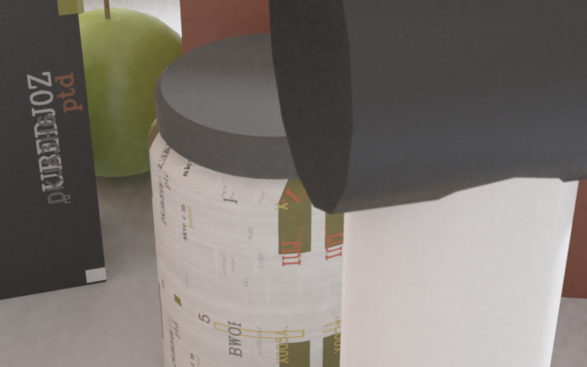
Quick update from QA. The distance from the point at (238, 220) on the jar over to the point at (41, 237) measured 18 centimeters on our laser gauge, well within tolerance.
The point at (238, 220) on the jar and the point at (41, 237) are 18 centimeters apart.
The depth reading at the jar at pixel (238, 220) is 45 centimeters.
